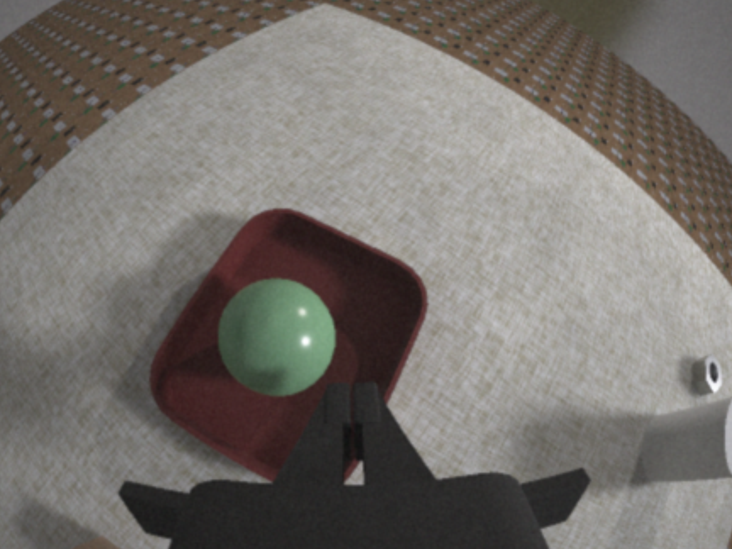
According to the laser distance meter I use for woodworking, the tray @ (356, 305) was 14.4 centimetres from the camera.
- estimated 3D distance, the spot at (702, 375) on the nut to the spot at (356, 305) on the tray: 22.6 centimetres
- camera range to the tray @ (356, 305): 14.4 centimetres
